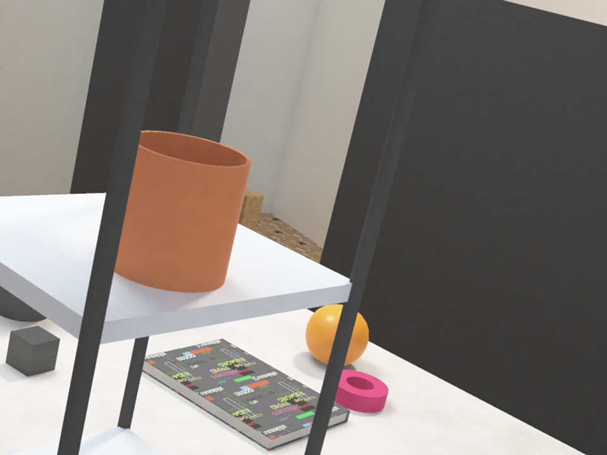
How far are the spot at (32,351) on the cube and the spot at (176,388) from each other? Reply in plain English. In the real scene, the spot at (32,351) on the cube and the spot at (176,388) are separated by 148 mm, point to point.
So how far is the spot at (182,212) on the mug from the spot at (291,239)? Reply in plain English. Measured point to point, the spot at (182,212) on the mug and the spot at (291,239) are 4284 mm apart.
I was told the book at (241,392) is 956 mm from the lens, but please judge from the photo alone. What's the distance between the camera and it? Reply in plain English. In camera coordinates, the book at (241,392) has a depth of 1041 mm.
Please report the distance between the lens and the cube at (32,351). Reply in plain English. The z-distance from the camera to the cube at (32,351) is 987 mm.
